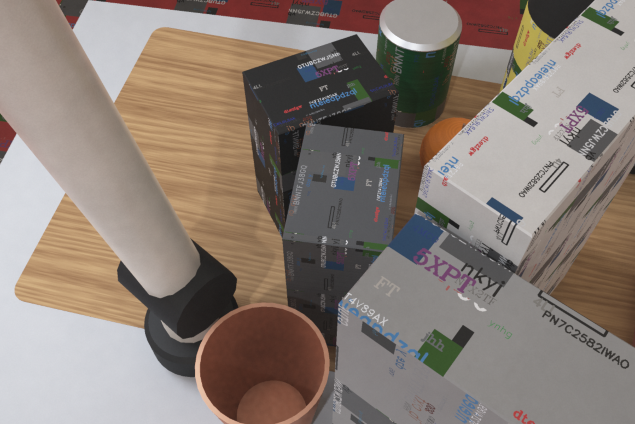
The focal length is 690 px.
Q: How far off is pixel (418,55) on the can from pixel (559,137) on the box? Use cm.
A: 32.8
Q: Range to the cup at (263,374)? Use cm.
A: 52.8
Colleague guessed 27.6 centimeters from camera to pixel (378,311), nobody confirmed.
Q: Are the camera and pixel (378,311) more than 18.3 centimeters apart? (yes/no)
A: Yes.
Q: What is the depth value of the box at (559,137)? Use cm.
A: 28.9
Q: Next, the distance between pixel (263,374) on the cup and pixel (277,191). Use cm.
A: 14.5
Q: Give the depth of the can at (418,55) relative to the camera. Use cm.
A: 59.9
